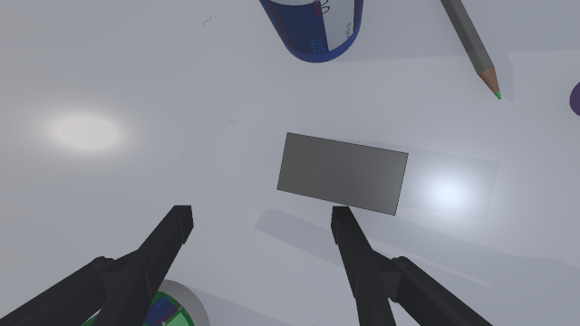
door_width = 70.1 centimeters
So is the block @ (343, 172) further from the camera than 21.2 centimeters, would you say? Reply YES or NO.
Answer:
NO
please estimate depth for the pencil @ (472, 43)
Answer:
14.1 centimeters or so.
